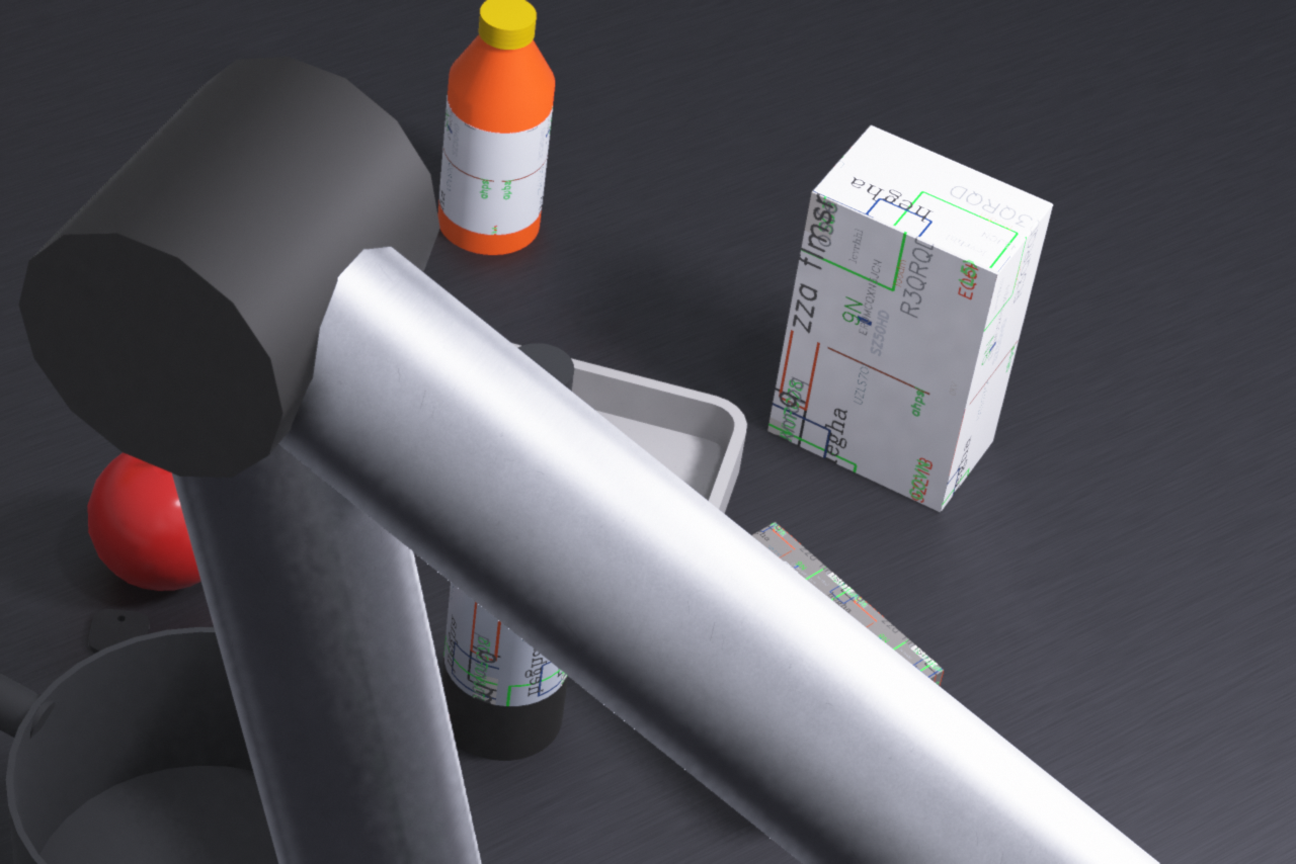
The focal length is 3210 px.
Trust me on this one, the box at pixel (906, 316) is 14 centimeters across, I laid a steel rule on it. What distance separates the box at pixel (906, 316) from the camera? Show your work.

Physical size = 14.0 cm (given)
Edges: (794, 290), (1016, 346)
Size in pixels = sqrt((1016 - 794)**2 + (346 - 290)**2) = 229 px
Distance from the camera = focal length * physical size / size in pixels = 3210 * 14.0 / 229 = 196.2 cm
